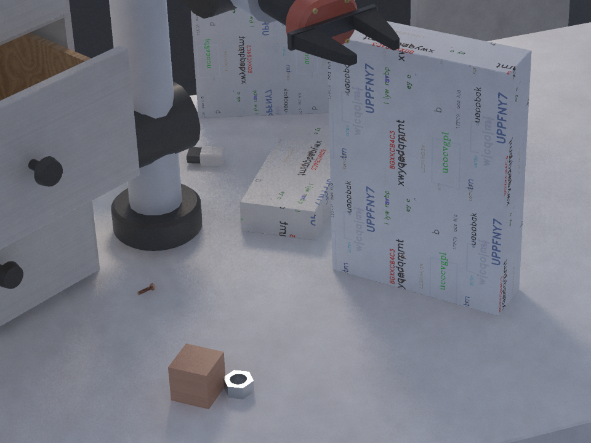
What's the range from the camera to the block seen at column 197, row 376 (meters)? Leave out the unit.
1.51
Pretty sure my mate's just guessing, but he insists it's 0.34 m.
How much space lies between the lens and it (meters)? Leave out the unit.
1.51
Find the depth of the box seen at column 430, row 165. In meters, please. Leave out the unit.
1.59
